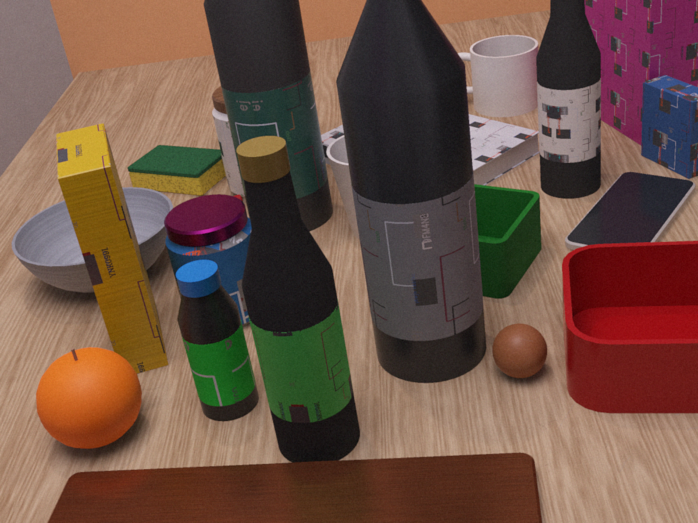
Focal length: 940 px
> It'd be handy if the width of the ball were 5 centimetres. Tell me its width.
About 4 centimetres.
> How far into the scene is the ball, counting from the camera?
About 68.1 centimetres.
